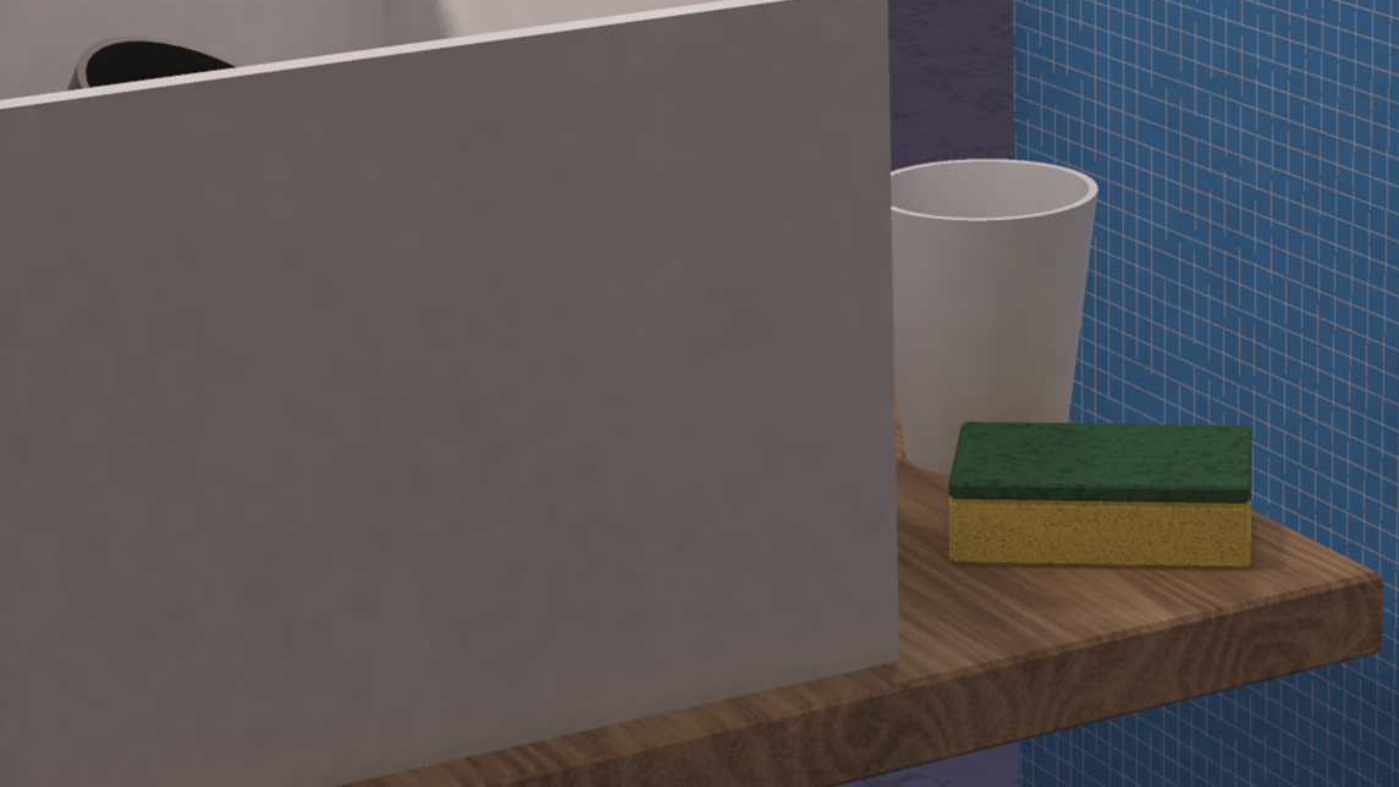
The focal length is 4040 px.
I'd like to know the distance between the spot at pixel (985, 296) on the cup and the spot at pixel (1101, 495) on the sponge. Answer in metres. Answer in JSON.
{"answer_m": 0.1}
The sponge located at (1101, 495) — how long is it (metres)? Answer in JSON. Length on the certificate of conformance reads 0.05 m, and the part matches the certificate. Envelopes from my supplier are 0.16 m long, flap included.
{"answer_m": 0.05}
